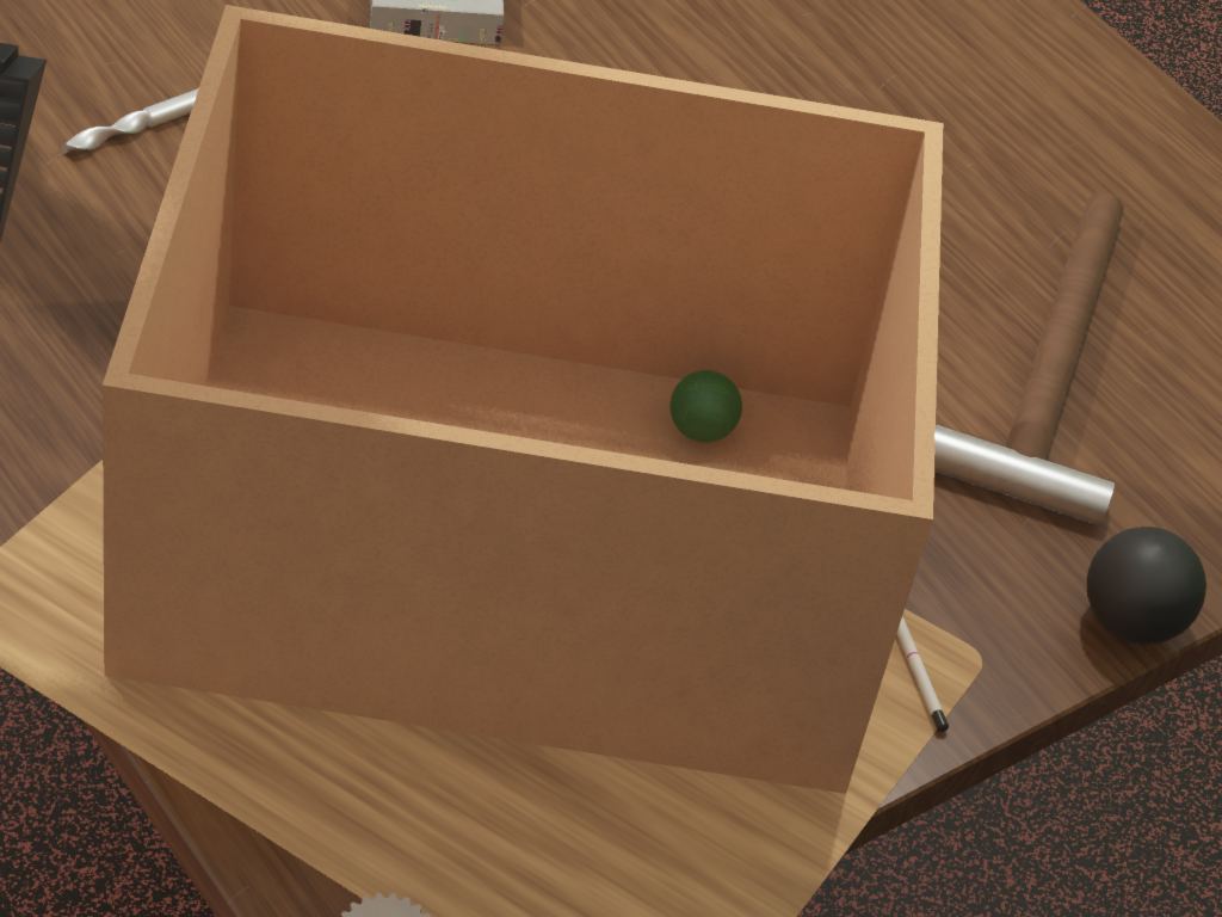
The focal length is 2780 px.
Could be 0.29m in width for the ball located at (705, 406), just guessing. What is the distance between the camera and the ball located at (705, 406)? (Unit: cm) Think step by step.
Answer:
True size ~ 4.2 cm
Opposite edges: (680, 431), (731, 380)
Size in the image = sqrt((731 - 680)**2 + (431 - 380)**2) = 72 px
Depth = focal length * true size / size in the image = 2780 * 4.2 / 72 = 162.2 cm
